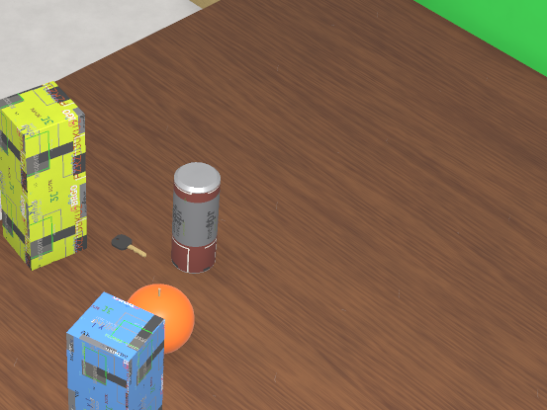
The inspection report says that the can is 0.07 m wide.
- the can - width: 0.07 m.
